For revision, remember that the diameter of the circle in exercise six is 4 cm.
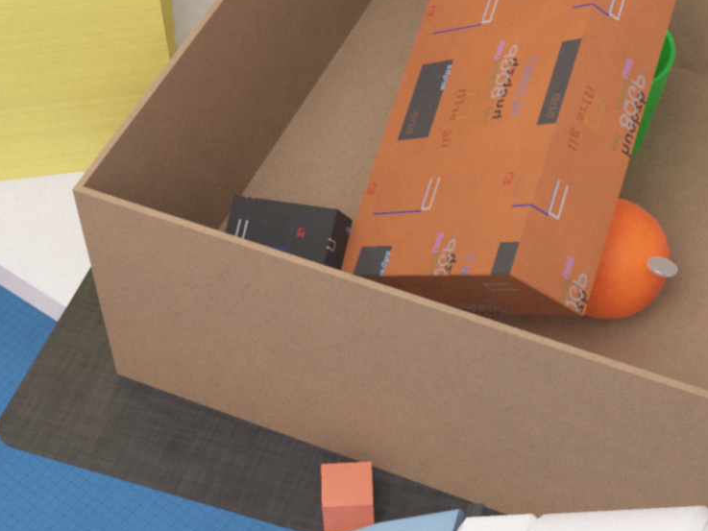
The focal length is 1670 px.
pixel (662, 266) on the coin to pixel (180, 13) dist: 45 cm
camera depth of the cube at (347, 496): 95 cm
